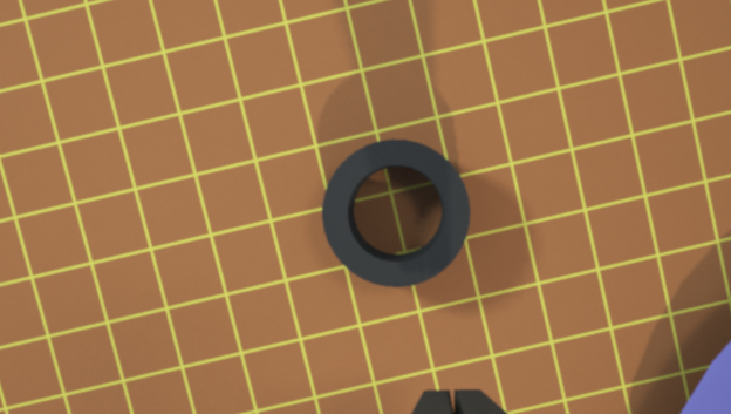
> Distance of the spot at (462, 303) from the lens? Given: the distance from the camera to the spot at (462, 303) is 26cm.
26cm
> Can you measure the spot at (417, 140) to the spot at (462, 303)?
about 8cm
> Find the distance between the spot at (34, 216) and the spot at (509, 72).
about 23cm
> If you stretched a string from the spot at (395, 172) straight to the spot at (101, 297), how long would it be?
about 15cm
